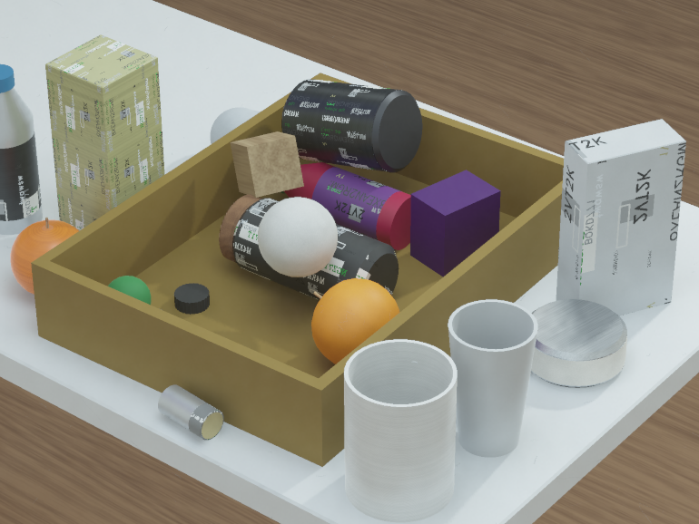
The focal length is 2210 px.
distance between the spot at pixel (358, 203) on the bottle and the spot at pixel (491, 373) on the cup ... 0.33 meters
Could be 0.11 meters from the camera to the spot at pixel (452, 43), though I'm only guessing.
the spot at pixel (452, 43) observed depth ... 4.18 meters
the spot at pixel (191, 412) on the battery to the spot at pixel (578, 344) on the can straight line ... 0.32 meters
